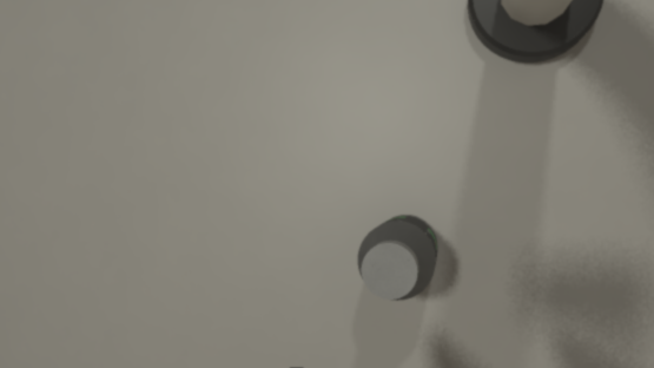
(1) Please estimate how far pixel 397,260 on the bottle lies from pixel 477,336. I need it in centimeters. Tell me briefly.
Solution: It comes to 14.4 cm.
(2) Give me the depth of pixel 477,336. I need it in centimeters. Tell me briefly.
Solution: That's 36.9 cm.
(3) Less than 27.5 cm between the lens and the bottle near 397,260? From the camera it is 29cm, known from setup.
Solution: No.
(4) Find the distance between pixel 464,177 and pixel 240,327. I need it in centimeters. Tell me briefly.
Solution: Straight line: 23.2 cm.
